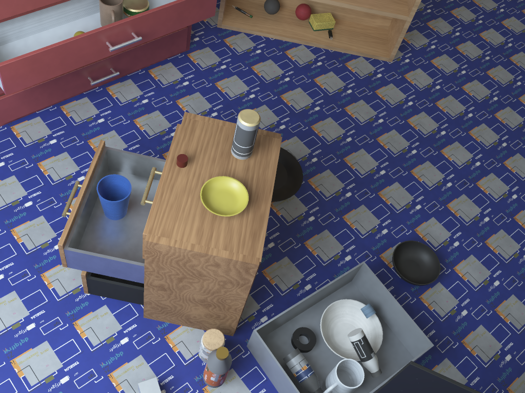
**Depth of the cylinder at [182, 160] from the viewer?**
1.38 meters

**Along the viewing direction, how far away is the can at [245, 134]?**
1.36 meters

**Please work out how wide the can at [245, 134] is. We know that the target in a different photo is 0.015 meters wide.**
0.05 meters

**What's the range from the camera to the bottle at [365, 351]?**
1.56 meters

